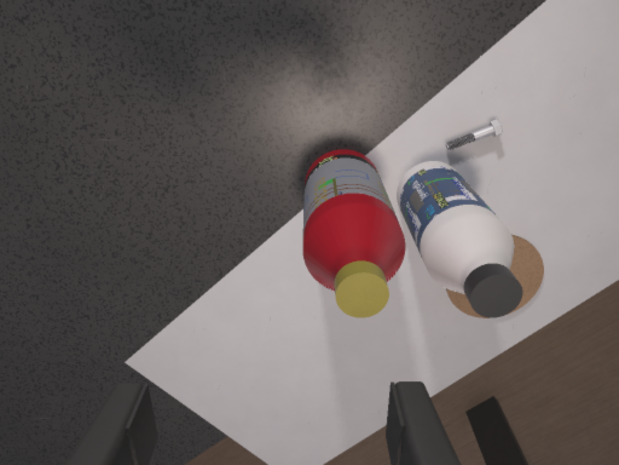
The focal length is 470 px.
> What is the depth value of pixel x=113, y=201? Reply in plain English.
The distance from the camera to pixel x=113, y=201 is 425 millimeters.
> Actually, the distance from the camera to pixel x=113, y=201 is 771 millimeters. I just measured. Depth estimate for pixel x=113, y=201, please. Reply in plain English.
In camera coordinates, pixel x=113, y=201 has a depth of 771 millimeters.
